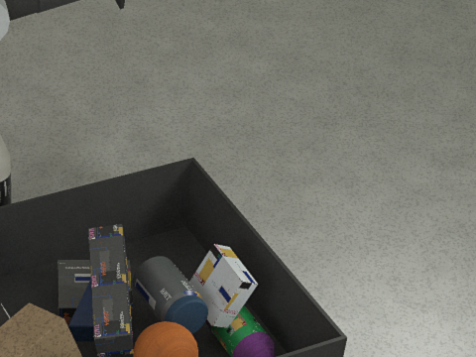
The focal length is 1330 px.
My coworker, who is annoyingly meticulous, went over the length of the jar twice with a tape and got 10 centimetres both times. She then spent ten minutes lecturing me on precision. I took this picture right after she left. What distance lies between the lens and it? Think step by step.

Actual size ~ 10.0 cm (your figure)
Endpoints: (142, 263), (197, 328)
Size in the image = sqrt((197 - 142)**2 + (328 - 263)**2) = 85 px
Distance from the camera = focal length * actual size / size in the image = 1330 * 10.0 / 85 = 156.5 cm
